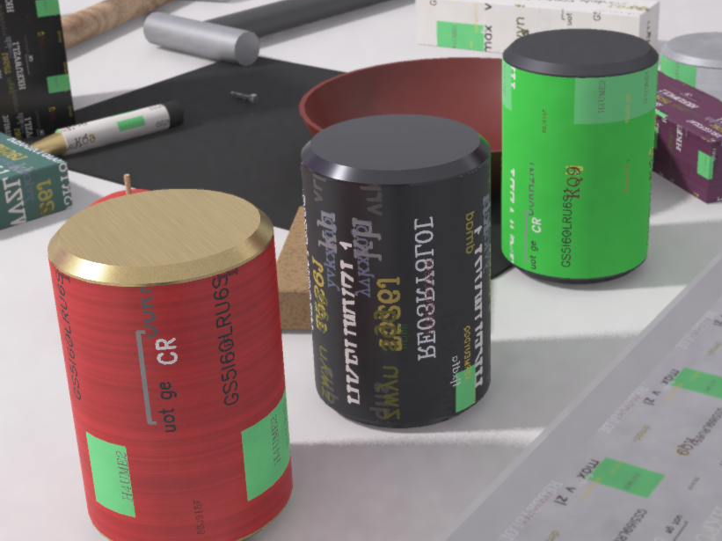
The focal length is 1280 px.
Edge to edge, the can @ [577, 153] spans 2.8 inches.
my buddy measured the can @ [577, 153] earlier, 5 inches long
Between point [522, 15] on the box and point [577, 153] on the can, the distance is 17 inches.
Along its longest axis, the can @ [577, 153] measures 5 inches.
